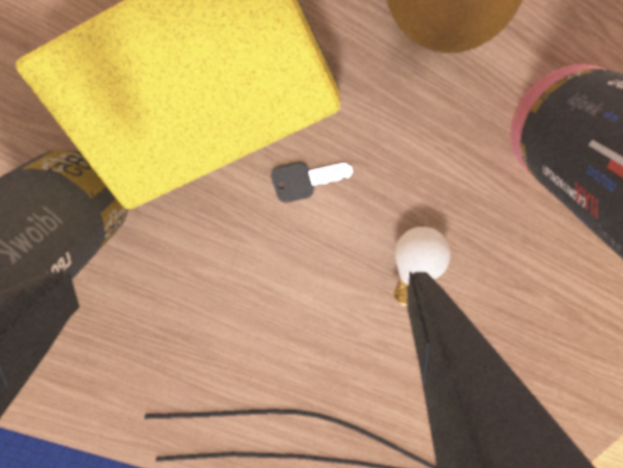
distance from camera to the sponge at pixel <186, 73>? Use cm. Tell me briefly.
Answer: The sponge at pixel <186, 73> sits about 19.1 centimetres away.
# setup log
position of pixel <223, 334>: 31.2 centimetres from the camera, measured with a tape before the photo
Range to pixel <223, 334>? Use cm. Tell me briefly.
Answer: 31.2 centimetres from the camera.
